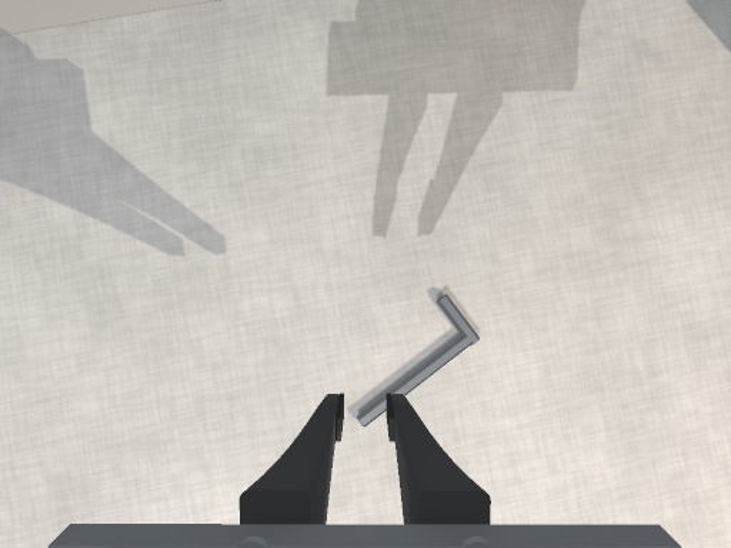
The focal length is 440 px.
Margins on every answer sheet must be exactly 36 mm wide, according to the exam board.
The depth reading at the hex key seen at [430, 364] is 216 mm.
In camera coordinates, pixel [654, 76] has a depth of 236 mm.
